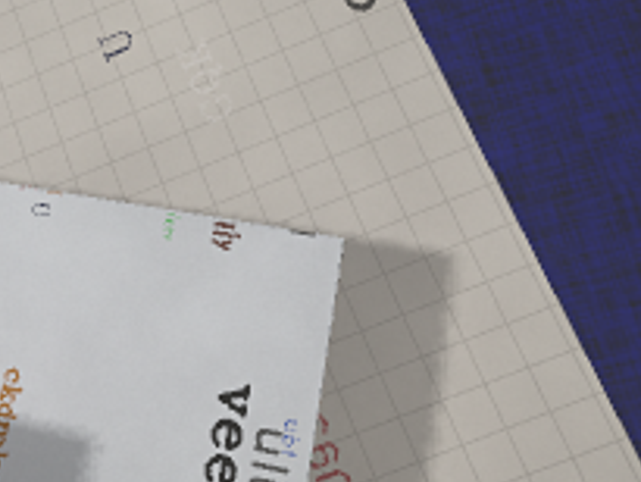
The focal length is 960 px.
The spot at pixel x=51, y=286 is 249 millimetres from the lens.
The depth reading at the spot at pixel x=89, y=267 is 250 millimetres.
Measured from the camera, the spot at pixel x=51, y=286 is 249 millimetres away.
